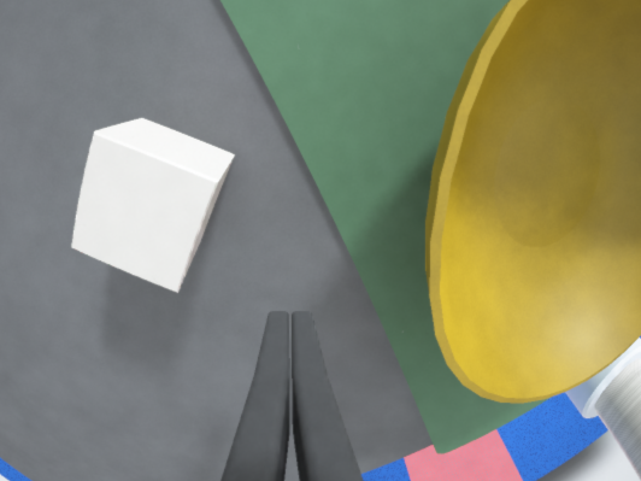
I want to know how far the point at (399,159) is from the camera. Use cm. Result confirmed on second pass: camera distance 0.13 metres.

13 cm

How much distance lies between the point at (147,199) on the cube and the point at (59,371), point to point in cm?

16.4 cm

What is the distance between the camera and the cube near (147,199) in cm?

8.7 cm

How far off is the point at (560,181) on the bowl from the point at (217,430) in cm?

24.4 cm

